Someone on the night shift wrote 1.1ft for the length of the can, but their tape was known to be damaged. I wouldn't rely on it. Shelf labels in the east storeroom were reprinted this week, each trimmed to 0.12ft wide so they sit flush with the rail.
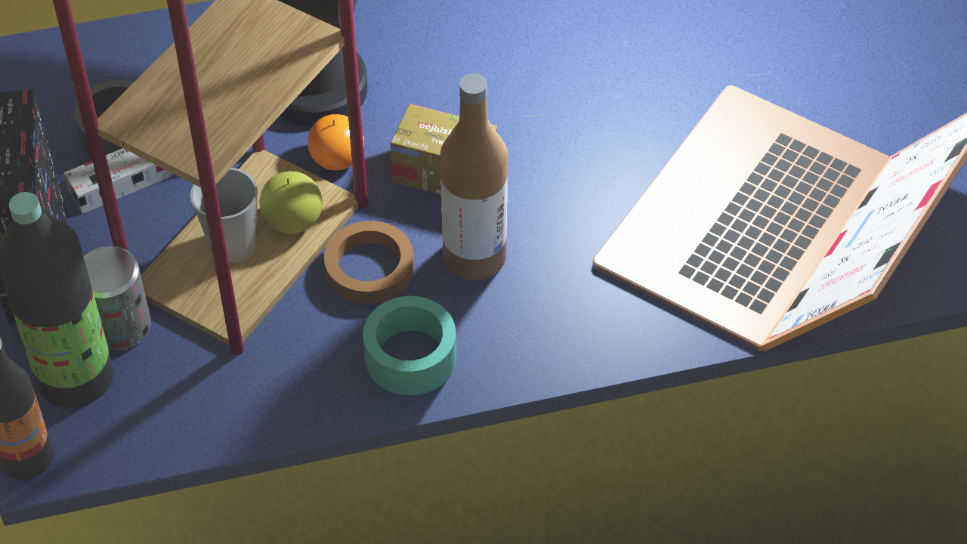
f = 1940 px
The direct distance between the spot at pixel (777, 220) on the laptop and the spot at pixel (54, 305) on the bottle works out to 2.8ft.
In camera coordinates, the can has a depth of 7.1ft.
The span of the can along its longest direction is 0.4ft.
